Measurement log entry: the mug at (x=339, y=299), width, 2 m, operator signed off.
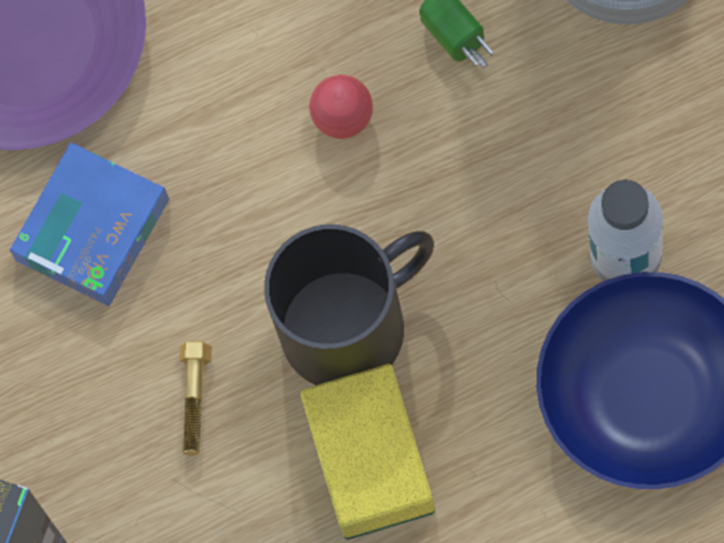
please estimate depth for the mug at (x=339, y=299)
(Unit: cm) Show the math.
2 m can't be right, so I'll go by the picture.
Real span ≈ 9.2 cm
Edge pixels: (265, 300), (400, 310)
Apparent span = √((400 − 265)² + (310 − 300)²) = 135 px
Focal length ≈ 3410 px
Distance = focal length × real span / apparent span = 3410 × 9.2 / 135 = 232.4 cm
